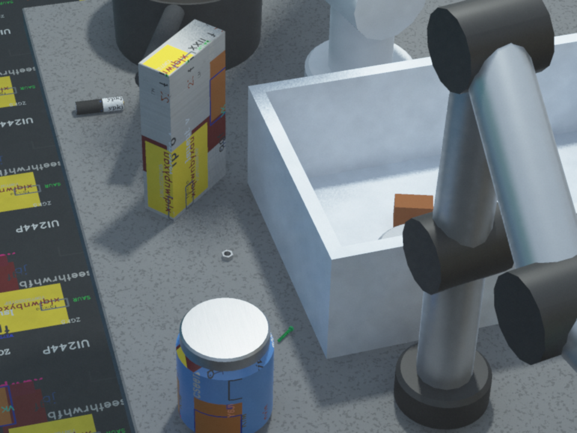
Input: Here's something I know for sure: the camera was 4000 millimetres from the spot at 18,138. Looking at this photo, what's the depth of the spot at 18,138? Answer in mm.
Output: 4000
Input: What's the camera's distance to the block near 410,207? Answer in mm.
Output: 2207
